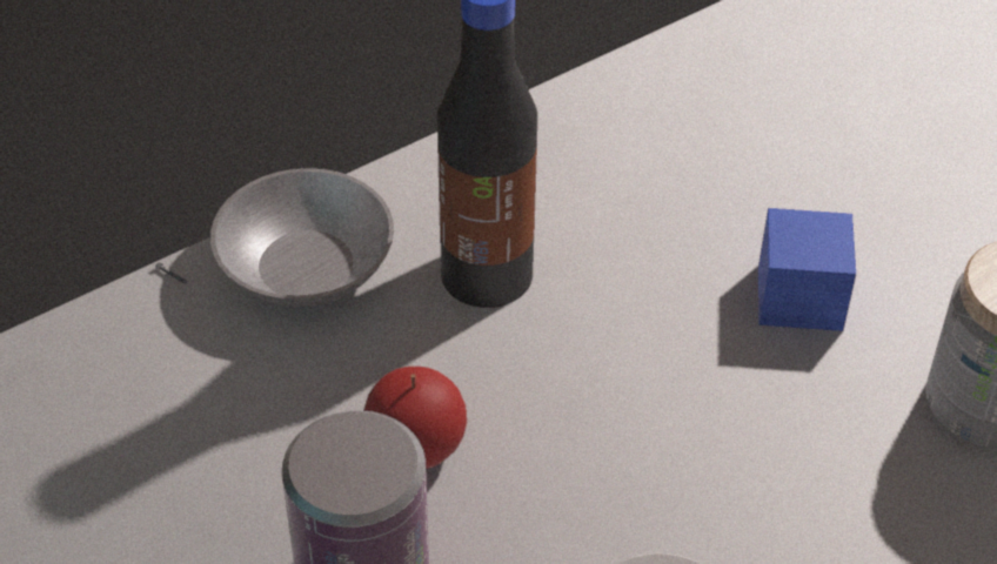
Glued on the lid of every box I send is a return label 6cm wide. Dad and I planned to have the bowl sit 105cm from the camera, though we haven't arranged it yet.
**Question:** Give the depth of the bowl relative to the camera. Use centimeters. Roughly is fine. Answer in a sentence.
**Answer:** Seen from the camera, the bowl lies at a depth of 117cm.

